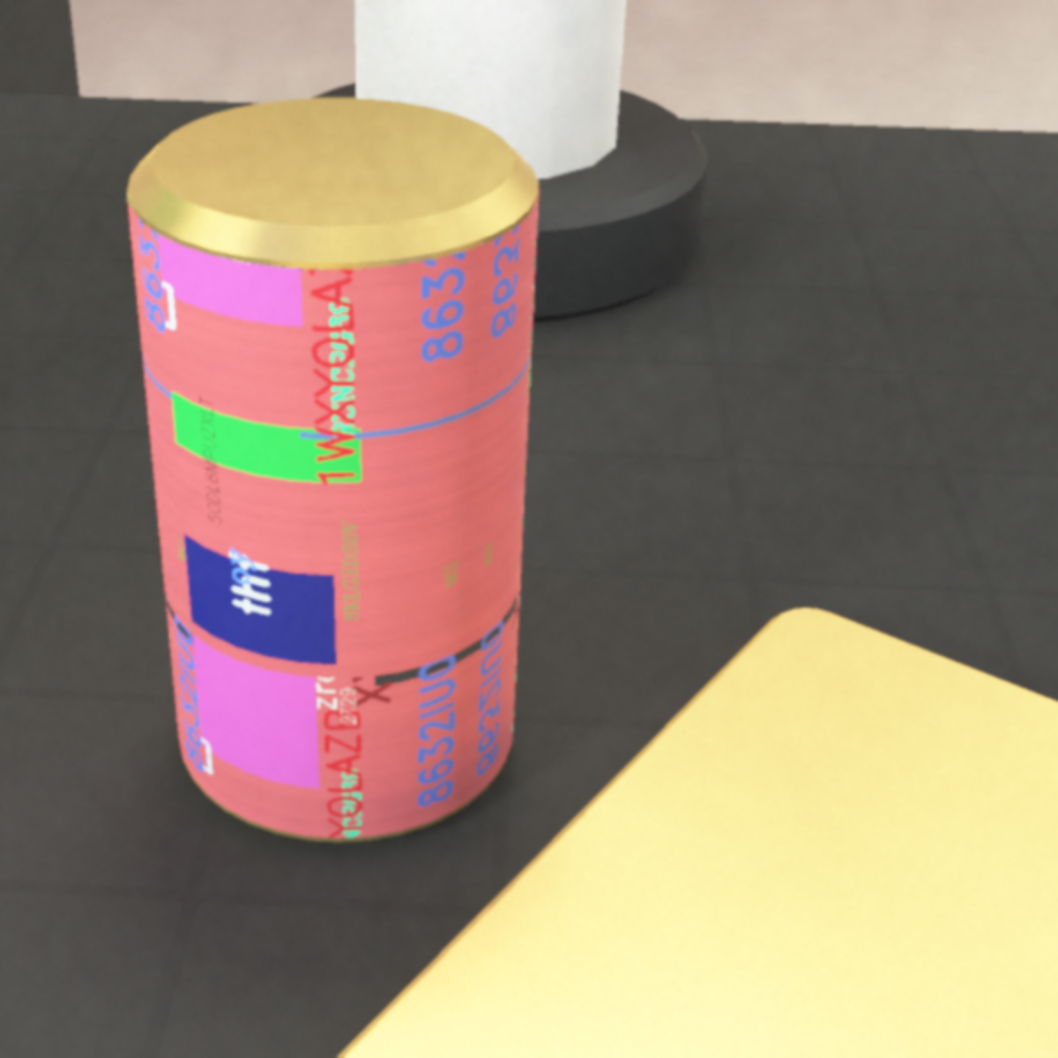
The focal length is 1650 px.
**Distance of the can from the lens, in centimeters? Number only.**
25.7

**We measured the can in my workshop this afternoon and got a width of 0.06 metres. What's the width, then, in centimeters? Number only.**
6

